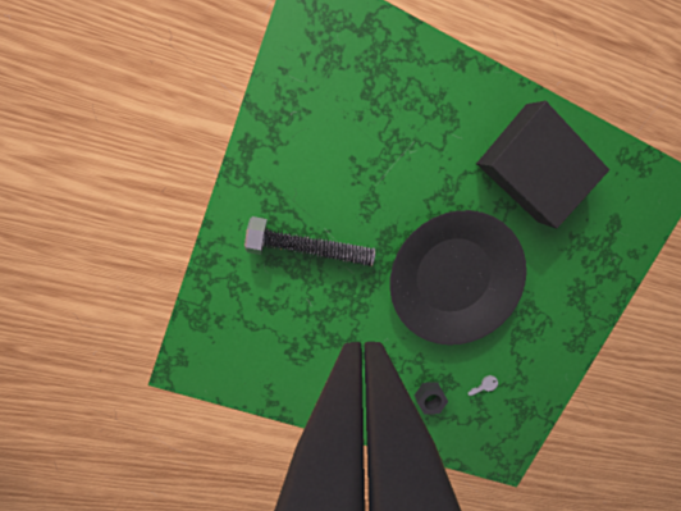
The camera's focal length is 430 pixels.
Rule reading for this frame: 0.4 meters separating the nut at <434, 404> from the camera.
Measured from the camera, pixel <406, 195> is 0.35 meters away.
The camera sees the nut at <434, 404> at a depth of 0.4 meters.
